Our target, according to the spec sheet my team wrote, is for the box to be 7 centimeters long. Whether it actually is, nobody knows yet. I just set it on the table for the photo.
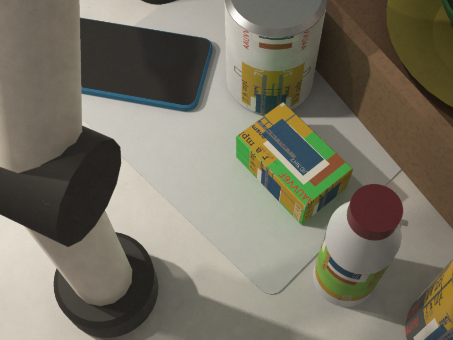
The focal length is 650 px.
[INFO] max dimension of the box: 8 centimeters
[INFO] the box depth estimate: 48 centimeters
